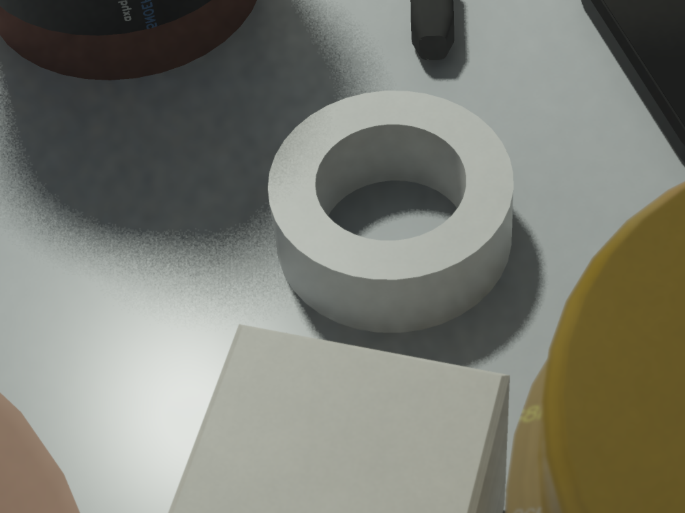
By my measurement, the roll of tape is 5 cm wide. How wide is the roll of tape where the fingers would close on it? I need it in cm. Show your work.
Physical size ≈ 5.0 cm (from the question)
No estimate is needed, so the answer is 5.0 cm.
